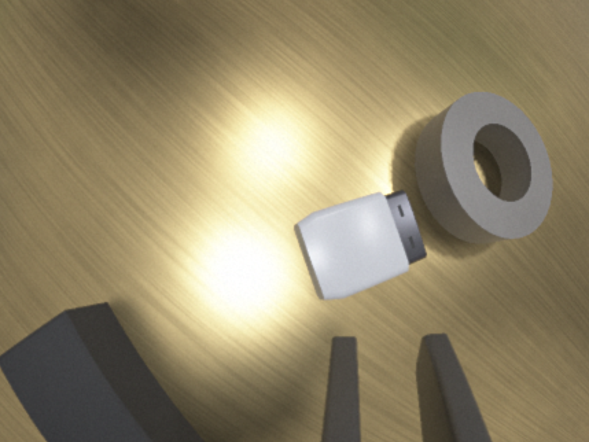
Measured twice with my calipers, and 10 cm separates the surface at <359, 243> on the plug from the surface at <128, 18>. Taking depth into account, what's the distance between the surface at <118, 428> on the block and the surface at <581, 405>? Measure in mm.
170mm
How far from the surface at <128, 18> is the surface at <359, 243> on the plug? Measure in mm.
100mm
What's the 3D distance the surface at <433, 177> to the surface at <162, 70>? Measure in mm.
85mm
